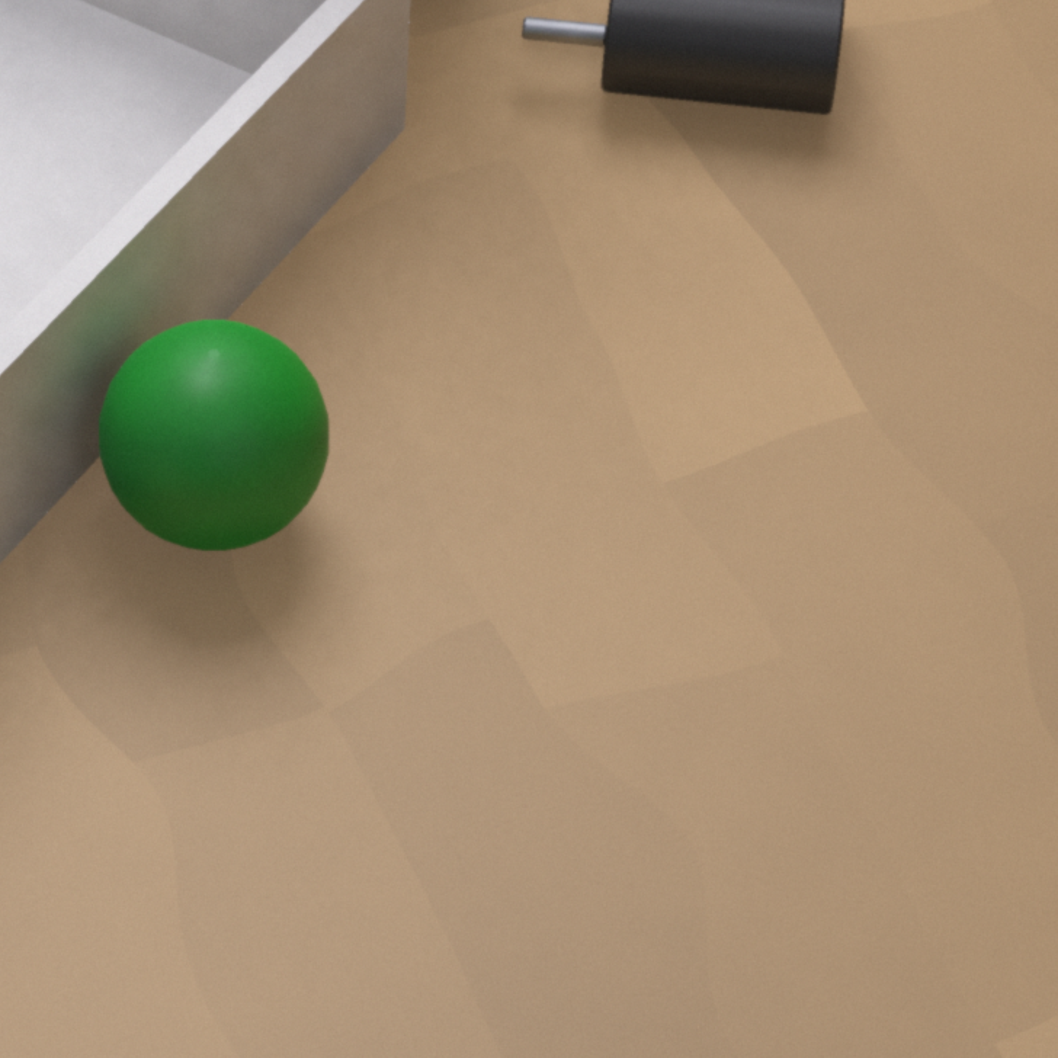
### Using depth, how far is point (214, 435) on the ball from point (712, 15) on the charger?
154 millimetres

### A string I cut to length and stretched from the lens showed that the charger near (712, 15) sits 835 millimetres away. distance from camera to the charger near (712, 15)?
835 millimetres

